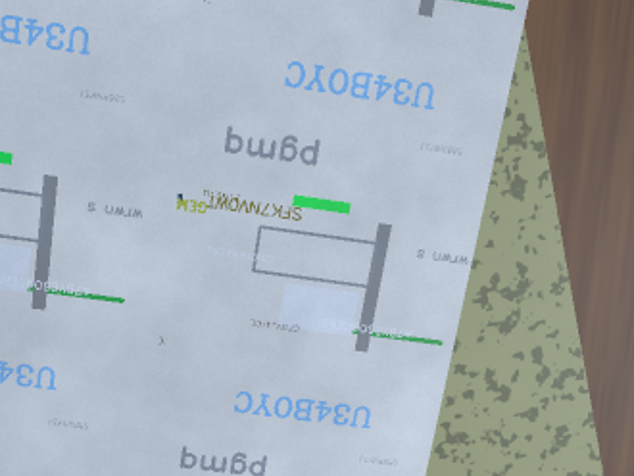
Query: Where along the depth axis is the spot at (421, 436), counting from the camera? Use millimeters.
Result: About 370 mm from the camera.
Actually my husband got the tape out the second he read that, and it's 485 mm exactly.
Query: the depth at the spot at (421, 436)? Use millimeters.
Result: It's 485 mm, as stated.
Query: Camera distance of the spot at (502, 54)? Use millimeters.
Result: 461 mm.
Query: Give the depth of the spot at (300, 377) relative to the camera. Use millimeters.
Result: 470 mm from the camera.
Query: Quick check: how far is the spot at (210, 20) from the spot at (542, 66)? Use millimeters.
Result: I get 168 mm.
